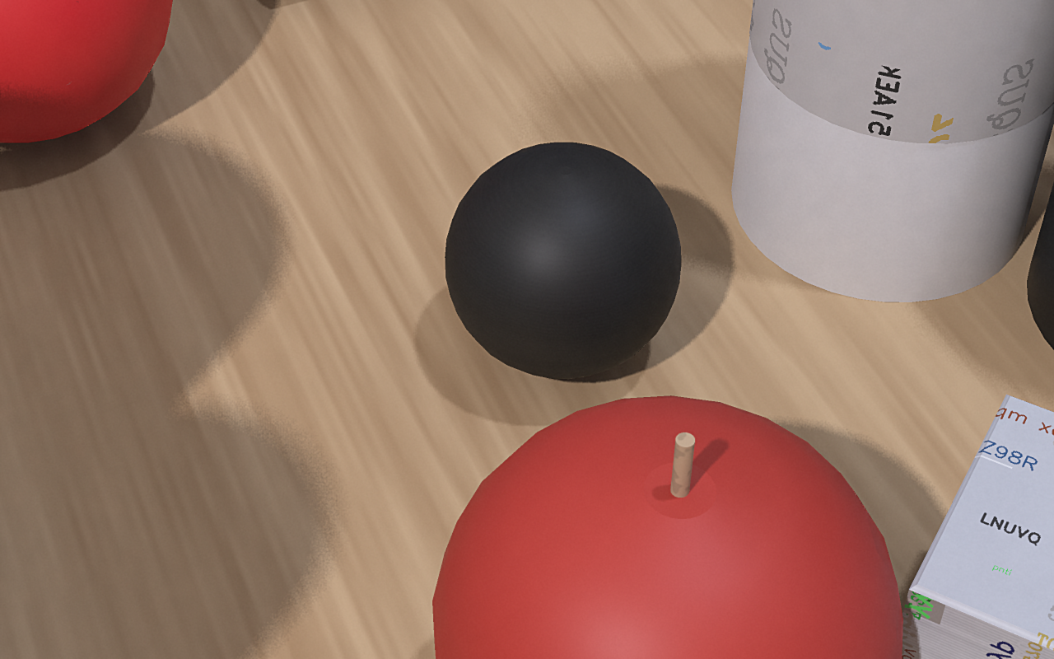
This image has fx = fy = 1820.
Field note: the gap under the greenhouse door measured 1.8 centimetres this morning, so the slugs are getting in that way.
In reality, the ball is 4.2 centimetres wide.
